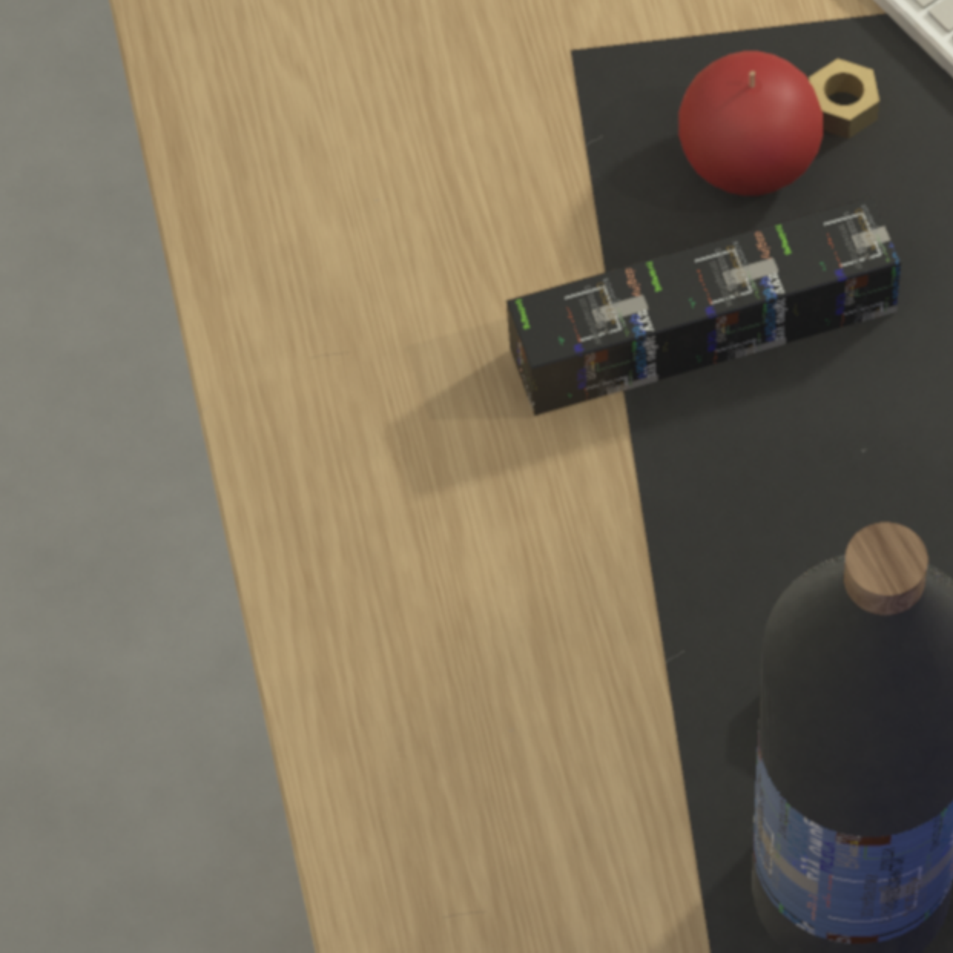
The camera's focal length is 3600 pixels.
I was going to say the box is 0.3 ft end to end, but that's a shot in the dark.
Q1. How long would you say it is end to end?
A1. Around 0.6 ft, longest side.

